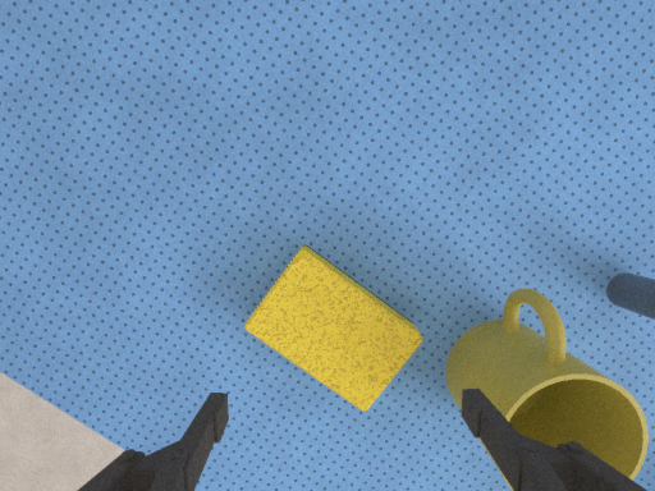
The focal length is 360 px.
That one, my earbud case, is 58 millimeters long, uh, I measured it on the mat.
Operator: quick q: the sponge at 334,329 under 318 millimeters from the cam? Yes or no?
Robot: yes
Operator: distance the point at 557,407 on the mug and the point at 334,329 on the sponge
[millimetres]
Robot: 179 millimeters
